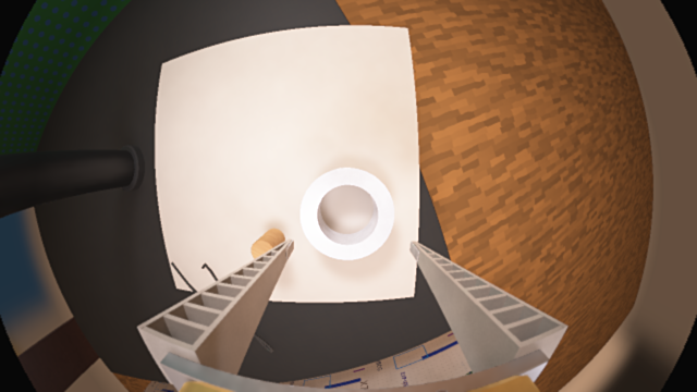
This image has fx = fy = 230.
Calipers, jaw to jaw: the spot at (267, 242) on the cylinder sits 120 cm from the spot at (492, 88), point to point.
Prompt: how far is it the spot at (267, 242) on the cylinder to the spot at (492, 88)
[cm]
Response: 120

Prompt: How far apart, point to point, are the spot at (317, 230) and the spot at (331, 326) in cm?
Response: 17.4

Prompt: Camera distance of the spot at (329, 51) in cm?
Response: 26

